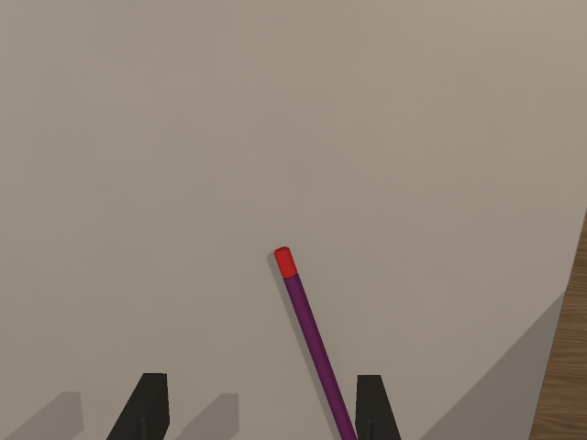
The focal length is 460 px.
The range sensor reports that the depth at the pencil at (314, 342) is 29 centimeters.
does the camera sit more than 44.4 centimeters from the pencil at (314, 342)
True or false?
False.
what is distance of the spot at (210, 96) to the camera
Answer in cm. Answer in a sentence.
Measured from the camera, the spot at (210, 96) is 26.3 centimeters away.
